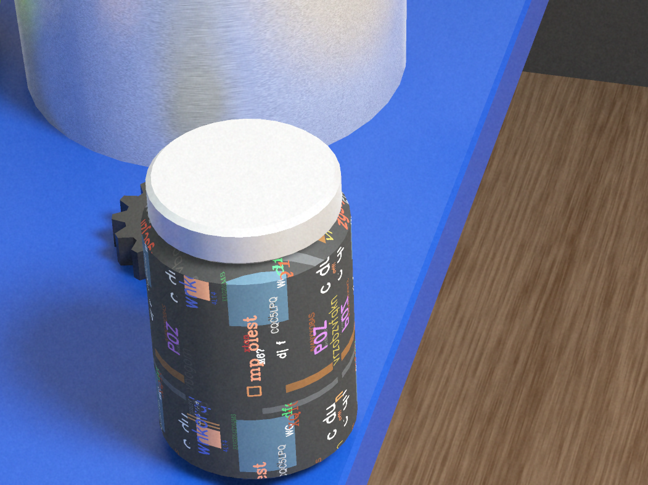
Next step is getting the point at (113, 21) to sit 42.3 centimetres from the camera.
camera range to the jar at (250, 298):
91.5 centimetres
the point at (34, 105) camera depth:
116.2 centimetres
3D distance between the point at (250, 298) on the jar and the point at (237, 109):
20.1 centimetres
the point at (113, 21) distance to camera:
108.2 centimetres
